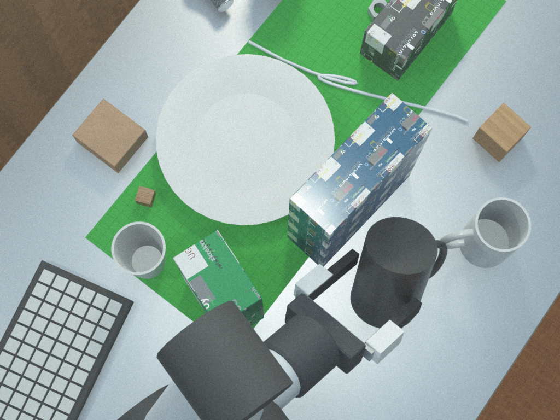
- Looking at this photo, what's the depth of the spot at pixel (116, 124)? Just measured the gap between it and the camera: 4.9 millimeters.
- It looks closer to 1301 millimeters, so I'd double-check that 4.9 millimeters.
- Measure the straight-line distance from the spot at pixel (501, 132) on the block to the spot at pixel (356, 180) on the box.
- 278 millimeters.
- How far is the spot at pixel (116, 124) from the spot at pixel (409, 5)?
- 410 millimeters.
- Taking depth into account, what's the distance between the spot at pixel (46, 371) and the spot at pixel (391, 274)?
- 451 millimeters.
